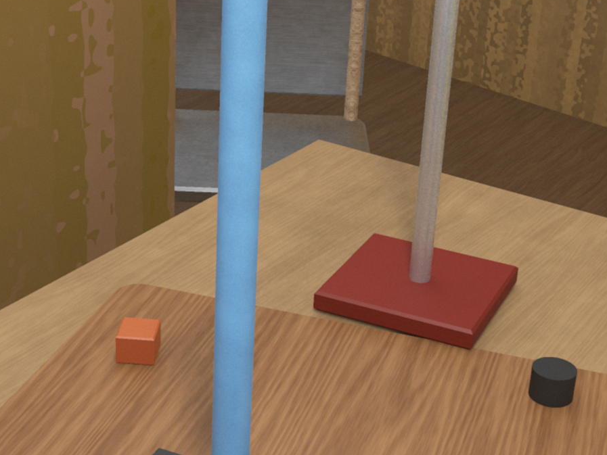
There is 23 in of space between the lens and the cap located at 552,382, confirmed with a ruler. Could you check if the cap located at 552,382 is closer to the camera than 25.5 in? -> yes
